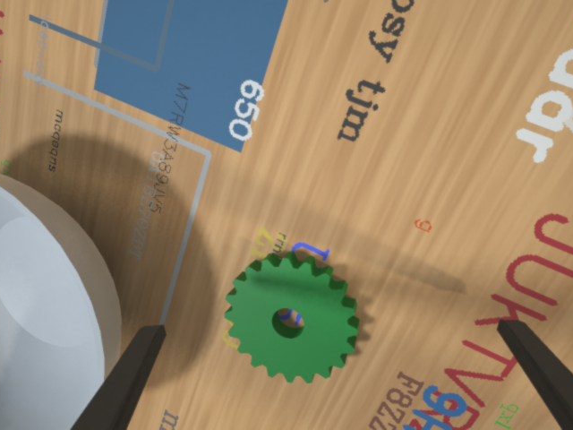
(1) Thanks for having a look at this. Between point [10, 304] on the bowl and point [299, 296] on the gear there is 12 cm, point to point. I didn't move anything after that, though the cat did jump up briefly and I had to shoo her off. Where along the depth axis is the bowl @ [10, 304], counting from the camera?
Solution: It's 14.8 cm away.
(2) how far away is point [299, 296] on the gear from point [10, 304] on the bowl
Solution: 12 cm
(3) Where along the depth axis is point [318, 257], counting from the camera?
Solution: It's 10.8 cm away.
